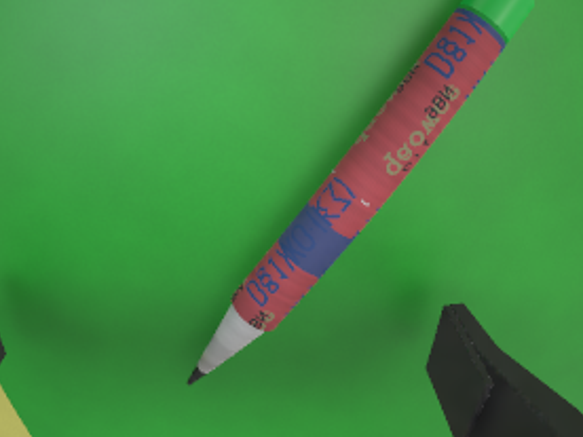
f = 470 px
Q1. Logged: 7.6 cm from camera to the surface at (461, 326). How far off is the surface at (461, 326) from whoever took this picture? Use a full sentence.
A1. Relative to the camera, the surface at (461, 326) sits at a depth of 7.6 cm.

